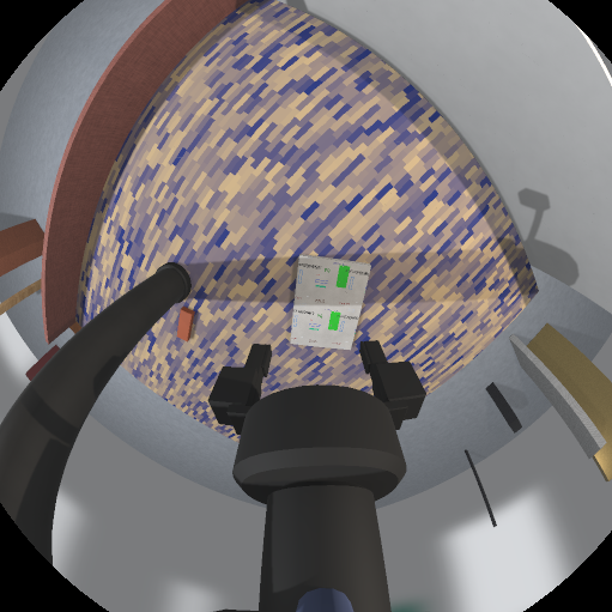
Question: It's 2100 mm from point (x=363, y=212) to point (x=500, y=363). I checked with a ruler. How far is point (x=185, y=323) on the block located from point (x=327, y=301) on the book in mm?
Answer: Straight line: 318 mm.

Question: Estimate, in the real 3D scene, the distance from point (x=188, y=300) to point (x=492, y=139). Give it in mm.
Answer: 729 mm

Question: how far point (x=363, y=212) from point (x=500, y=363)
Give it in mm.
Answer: Based on your figure, 2100 mm.

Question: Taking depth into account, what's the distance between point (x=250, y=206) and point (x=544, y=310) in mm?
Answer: 2354 mm

